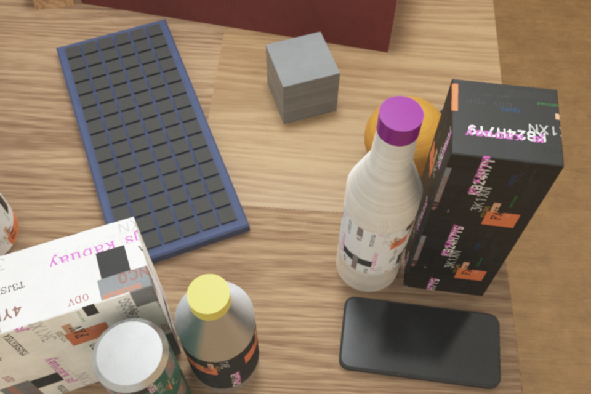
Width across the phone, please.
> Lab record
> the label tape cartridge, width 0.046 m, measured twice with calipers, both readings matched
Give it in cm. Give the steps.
Distance ≈ 59.6 cm
Edges: (417, 379), (427, 306)
Apparent size = √((427 − 417)² + (379 − 306)²) = 74 px
Focal length ≈ 670 px
Physical size = distance × apparent size ÷ focal length = 59.6 × 74 ÷ 670 = 6.6 cm
